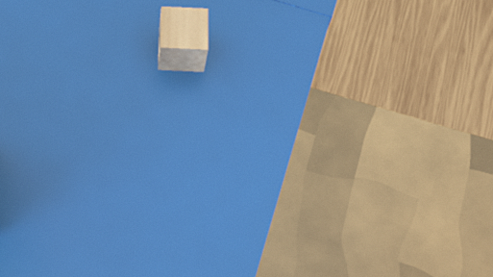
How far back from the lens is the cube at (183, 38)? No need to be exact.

41 cm

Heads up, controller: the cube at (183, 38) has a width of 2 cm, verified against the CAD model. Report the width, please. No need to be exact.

2 cm

